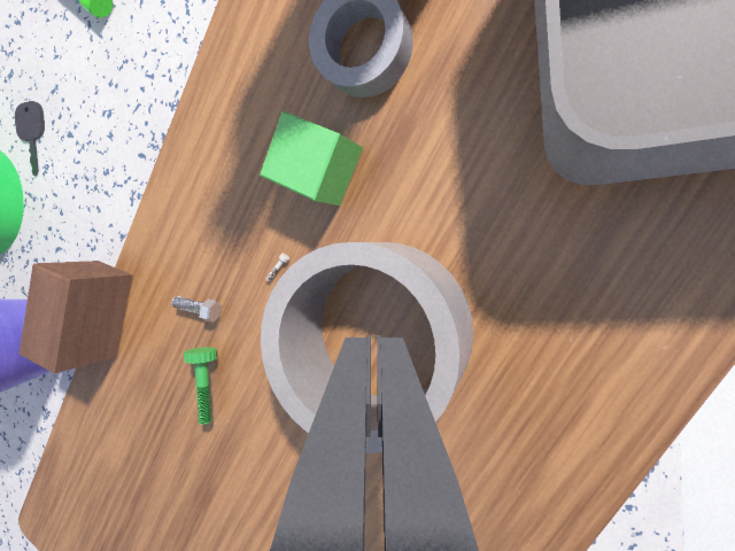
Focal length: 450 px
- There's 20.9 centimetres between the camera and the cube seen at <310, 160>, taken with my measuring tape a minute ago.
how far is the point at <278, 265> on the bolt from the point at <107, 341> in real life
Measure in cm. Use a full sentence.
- The point at <278, 265> on the bolt and the point at <107, 341> are 13.2 centimetres apart.
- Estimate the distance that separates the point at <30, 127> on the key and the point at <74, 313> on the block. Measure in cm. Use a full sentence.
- The 3D distance between the point at <30, 127> on the key and the point at <74, 313> on the block comes to 14.8 centimetres.
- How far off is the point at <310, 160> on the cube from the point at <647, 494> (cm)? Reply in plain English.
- Straight-line distance, the point at <310, 160> on the cube to the point at <647, 494>: 21.2 centimetres.
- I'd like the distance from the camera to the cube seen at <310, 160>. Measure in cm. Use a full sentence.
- The range from the camera to the cube seen at <310, 160> is 20.9 centimetres.
